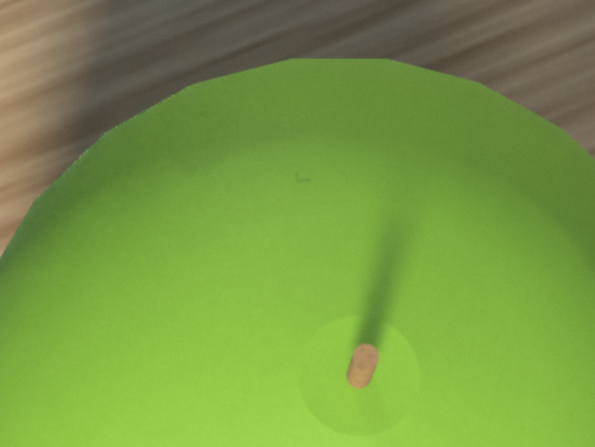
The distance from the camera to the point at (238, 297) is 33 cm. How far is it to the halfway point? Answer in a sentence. That comes to 16.5 cm.
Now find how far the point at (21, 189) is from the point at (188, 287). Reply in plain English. Straight-line distance, the point at (188, 287) to the point at (21, 189): 8 cm.
